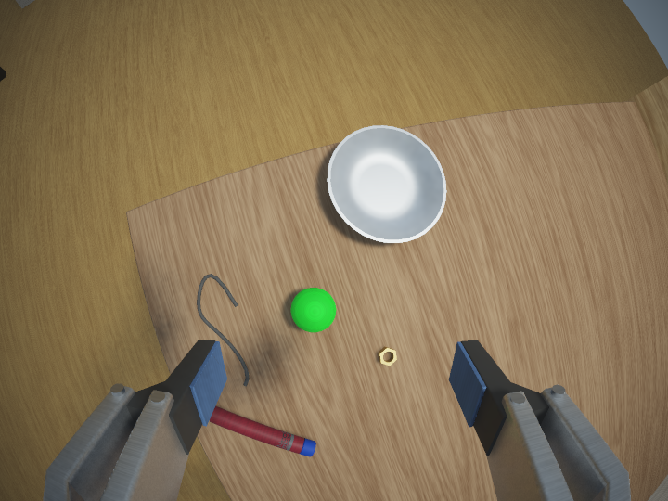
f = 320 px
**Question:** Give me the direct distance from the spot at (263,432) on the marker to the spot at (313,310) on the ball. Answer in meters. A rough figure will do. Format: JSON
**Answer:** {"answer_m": 0.13}

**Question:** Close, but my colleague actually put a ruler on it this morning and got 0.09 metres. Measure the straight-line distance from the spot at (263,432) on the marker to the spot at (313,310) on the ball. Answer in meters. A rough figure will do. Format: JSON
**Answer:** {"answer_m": 0.09}

